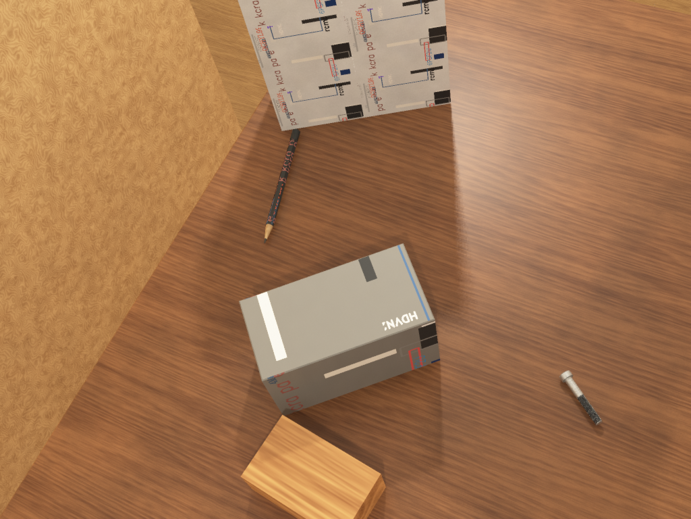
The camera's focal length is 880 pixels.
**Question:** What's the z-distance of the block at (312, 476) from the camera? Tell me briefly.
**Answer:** Somewhere near 62cm.

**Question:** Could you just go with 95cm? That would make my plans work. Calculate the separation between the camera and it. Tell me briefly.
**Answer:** Approximately 62cm.

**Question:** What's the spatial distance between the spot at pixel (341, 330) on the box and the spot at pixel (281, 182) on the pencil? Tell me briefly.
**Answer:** They're about 20cm apart.

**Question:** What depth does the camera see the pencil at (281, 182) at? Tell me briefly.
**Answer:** Maybe 78cm.

